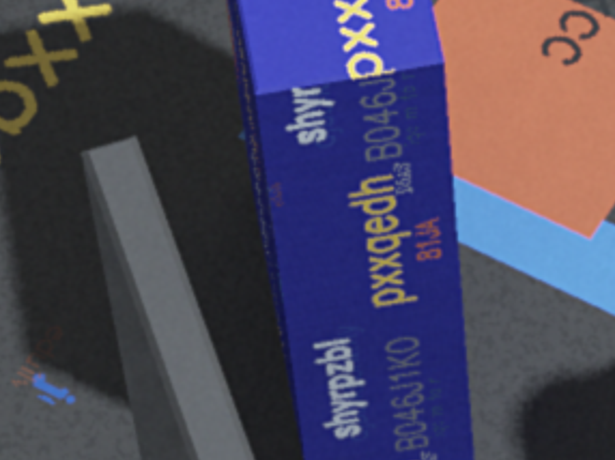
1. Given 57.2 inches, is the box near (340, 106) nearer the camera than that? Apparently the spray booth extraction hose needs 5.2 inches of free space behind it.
Yes
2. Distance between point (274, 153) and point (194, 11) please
8.2 inches
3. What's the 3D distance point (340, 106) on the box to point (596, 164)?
7.6 inches
